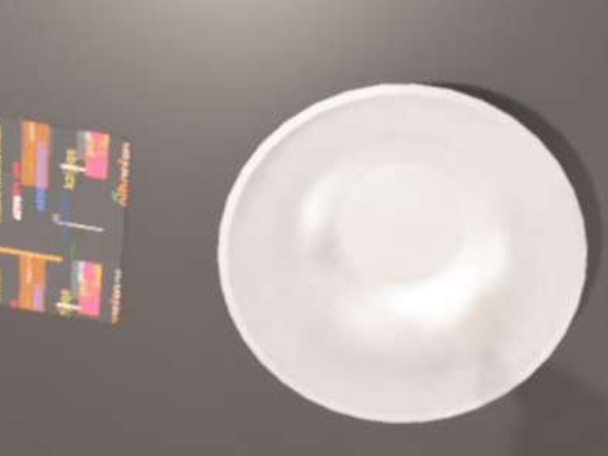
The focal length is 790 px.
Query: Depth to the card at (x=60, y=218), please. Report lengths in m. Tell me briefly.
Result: Around 0.348 meters.
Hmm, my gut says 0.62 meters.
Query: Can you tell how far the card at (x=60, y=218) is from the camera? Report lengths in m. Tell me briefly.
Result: Roughly 0.348 meters.
